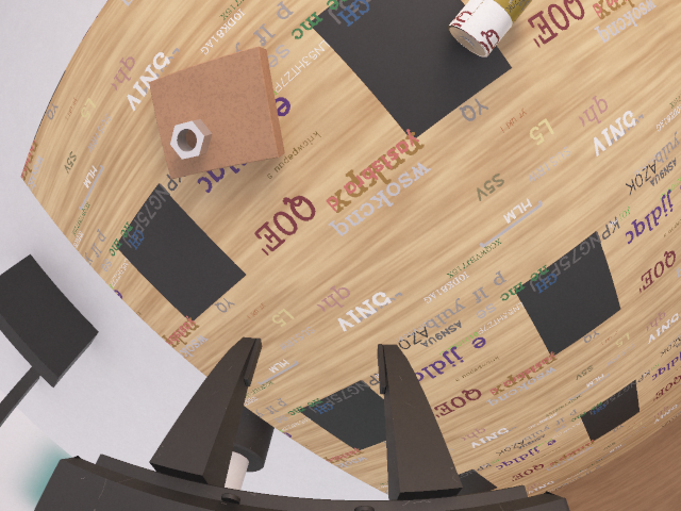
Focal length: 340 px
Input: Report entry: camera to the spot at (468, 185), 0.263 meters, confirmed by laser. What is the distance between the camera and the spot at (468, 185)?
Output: 0.263 meters
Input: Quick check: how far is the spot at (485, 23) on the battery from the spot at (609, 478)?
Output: 0.804 meters
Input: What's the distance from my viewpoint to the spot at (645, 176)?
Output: 0.234 meters
